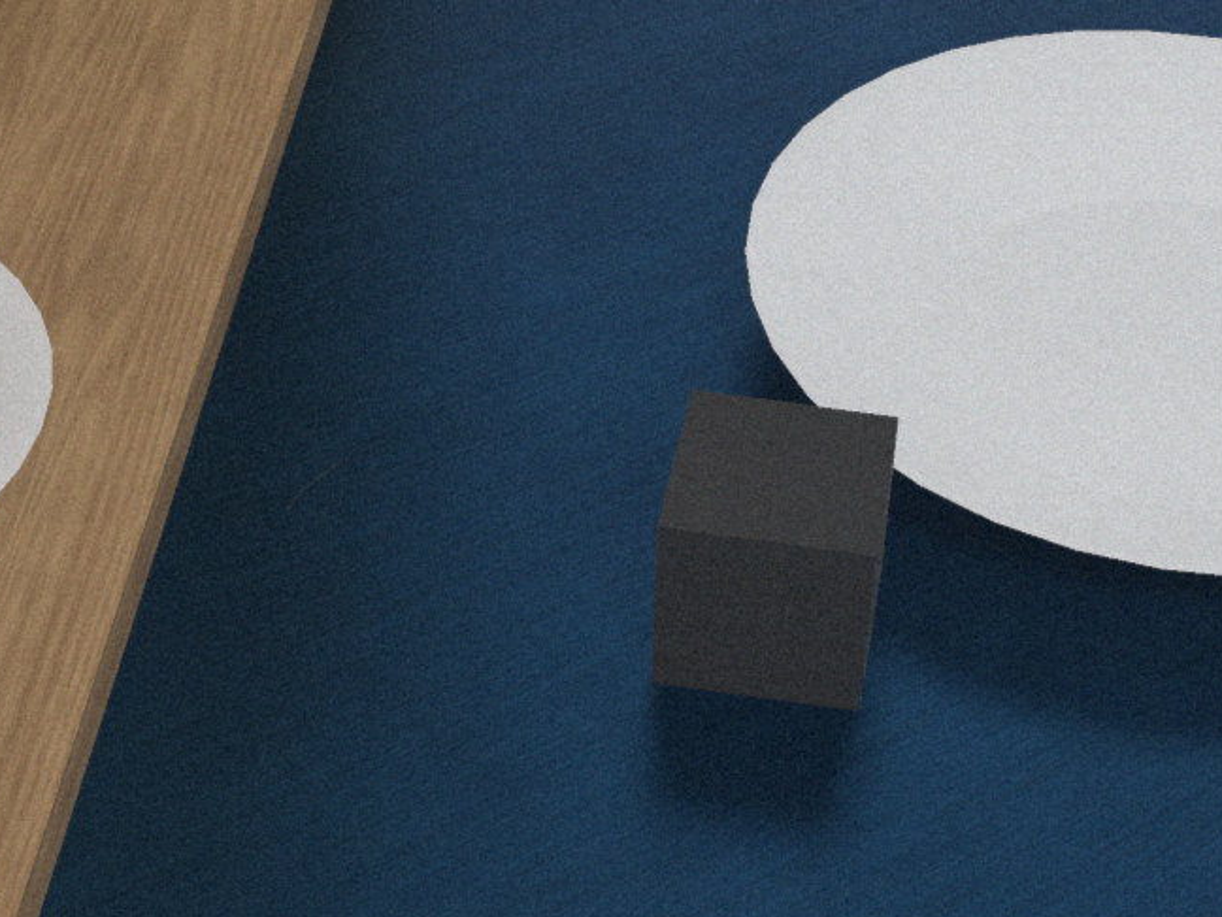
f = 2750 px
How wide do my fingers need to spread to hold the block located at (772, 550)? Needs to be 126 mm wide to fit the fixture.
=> 42 mm.
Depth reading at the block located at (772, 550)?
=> 505 mm.
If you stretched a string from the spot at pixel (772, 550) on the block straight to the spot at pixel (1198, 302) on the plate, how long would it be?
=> 166 mm.
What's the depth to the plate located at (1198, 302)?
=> 627 mm.
